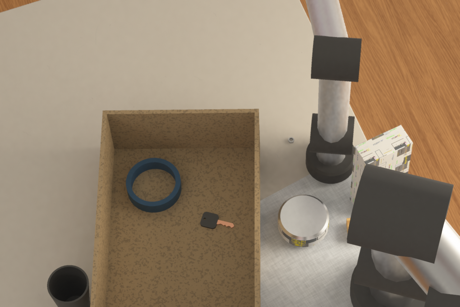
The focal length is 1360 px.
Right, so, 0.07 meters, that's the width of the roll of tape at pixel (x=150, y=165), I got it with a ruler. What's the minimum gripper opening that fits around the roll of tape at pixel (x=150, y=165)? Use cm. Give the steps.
Actual size ≈ 7.0 cm, as given
There's nothing to calculate: the width is 7.0 cm.
